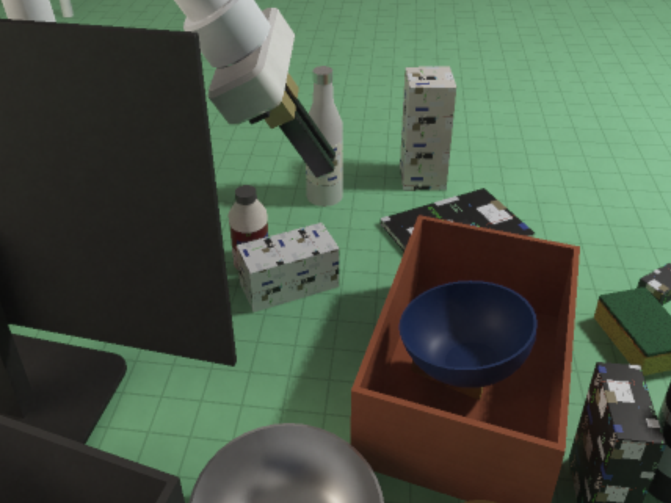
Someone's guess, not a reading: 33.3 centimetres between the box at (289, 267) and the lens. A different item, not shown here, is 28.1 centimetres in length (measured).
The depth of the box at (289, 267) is 93.6 centimetres.
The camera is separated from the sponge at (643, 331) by 84.8 centimetres.
